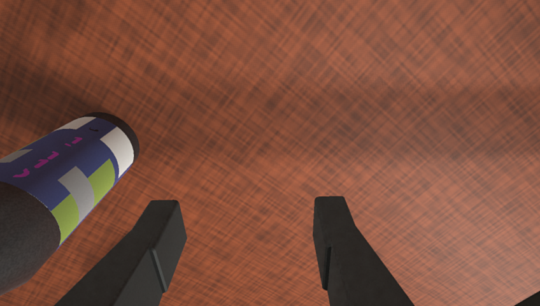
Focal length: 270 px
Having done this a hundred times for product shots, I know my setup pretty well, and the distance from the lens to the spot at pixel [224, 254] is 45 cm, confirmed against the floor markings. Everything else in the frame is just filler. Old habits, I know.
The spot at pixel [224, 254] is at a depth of 45 cm.
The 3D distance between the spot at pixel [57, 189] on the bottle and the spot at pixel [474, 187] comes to 51.5 cm.
